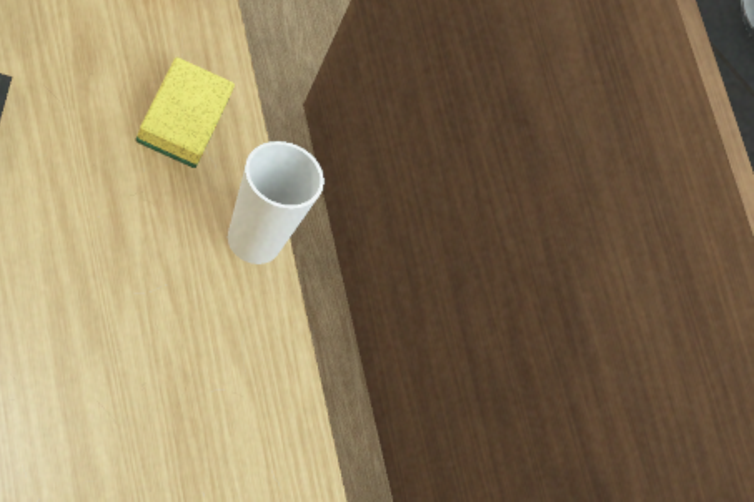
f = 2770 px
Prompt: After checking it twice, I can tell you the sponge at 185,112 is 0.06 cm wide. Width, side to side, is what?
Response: I think there's been a mix-up: it looks like 0.06 m, not 0.06 cm.

